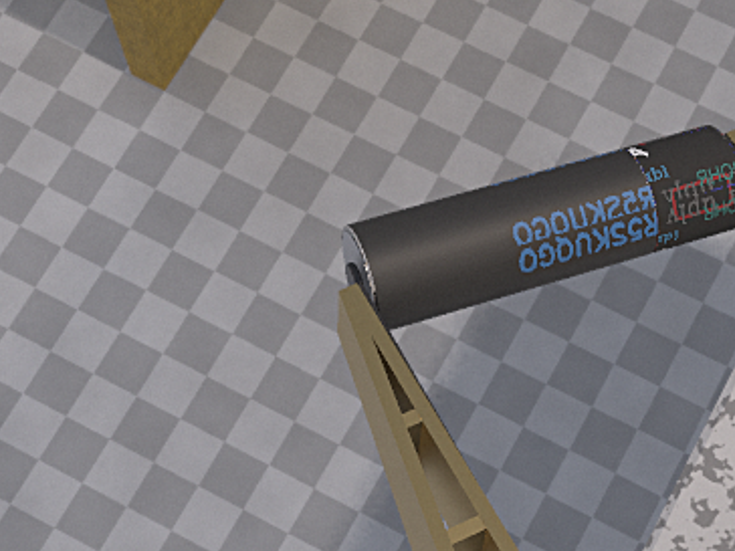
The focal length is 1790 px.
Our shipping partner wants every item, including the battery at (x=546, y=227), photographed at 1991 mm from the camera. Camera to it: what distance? 284 mm.
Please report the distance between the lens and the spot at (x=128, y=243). 1383 mm.
